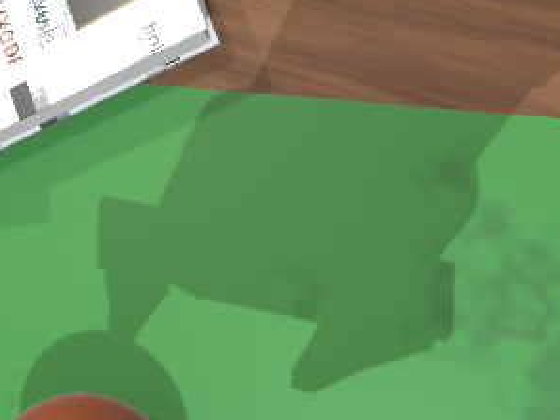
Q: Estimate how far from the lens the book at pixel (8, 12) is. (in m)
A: ~0.231 meters
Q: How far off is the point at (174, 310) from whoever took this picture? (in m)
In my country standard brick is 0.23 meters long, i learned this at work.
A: ~0.229 meters
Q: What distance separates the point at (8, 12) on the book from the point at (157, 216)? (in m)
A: ~0.081 meters
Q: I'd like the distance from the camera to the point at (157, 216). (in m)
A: ~0.233 meters
